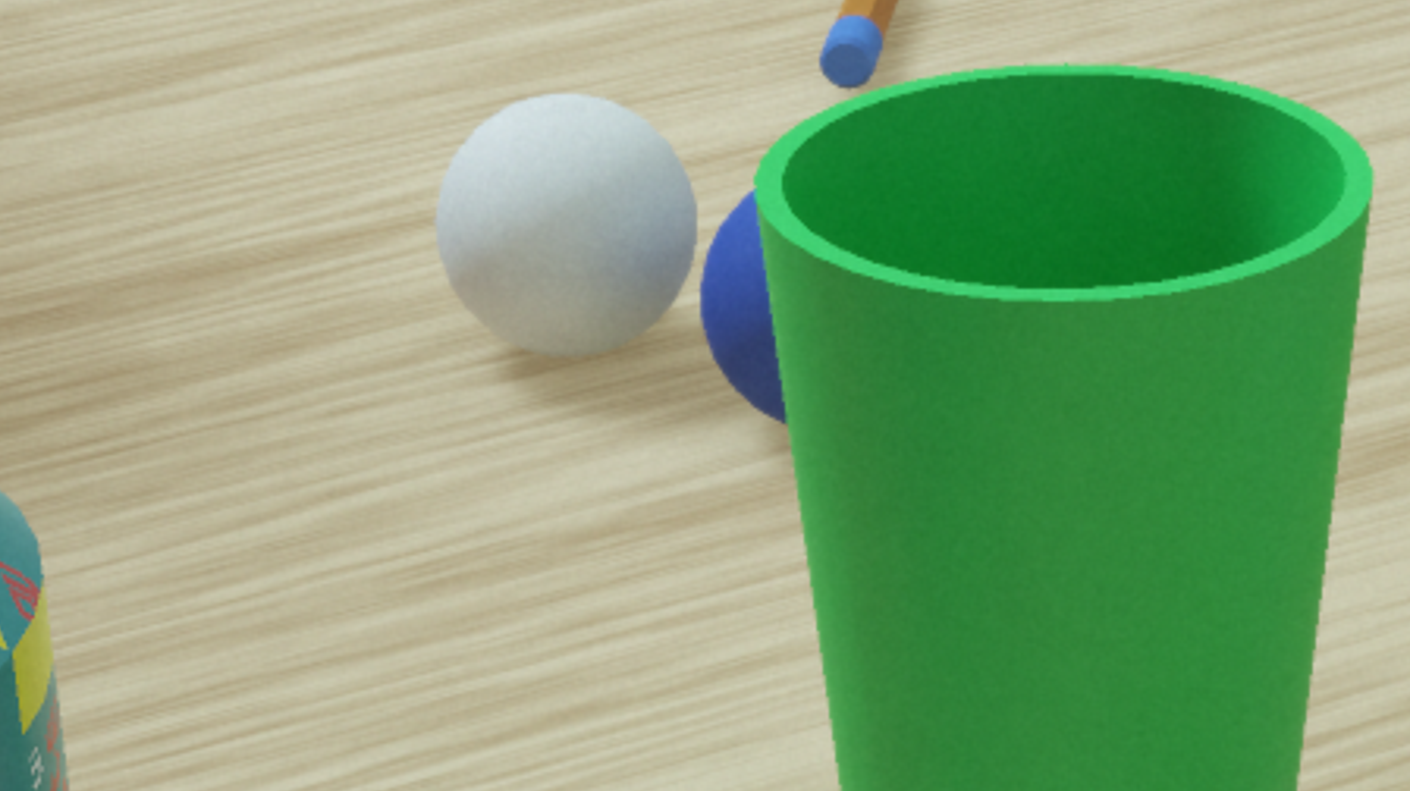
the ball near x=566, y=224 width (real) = 3.9 cm.
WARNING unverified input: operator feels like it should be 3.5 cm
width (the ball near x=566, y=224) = 3.9 cm.
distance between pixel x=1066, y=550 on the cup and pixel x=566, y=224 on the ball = 22.6 cm.
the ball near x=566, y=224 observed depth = 72.2 cm.
